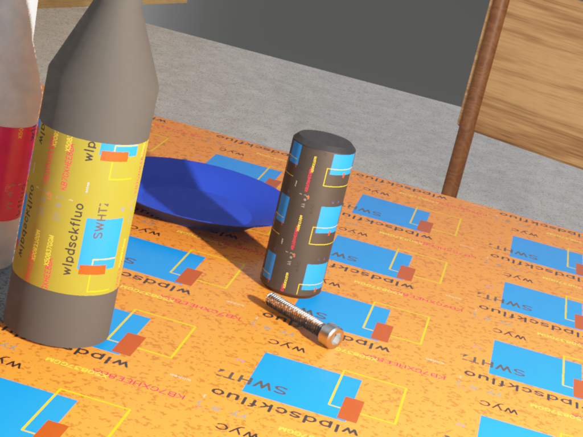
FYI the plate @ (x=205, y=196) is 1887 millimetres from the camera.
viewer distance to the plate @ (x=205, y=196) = 1887 millimetres
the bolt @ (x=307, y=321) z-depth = 1516 millimetres
